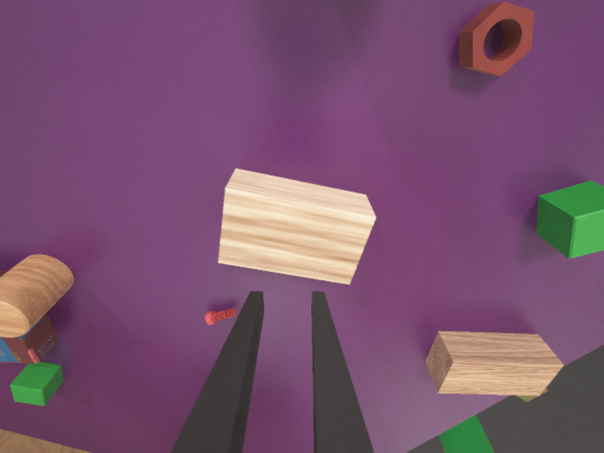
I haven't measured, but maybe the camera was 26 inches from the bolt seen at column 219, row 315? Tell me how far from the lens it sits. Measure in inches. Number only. 11.4
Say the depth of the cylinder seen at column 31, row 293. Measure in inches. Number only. 9.2
